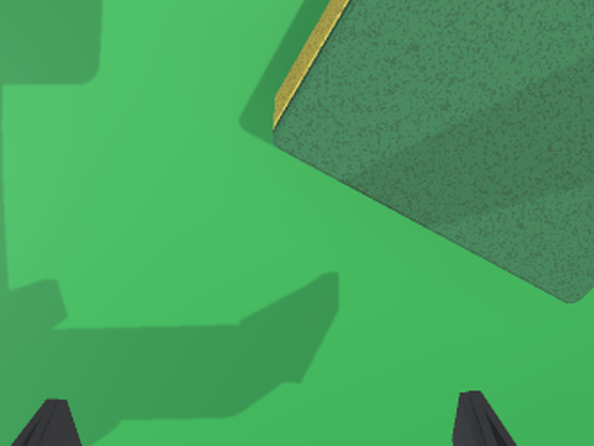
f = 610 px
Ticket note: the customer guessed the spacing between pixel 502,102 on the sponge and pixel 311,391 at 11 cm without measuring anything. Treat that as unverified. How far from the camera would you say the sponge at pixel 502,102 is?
15 cm.

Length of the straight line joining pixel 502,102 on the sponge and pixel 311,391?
14 cm.

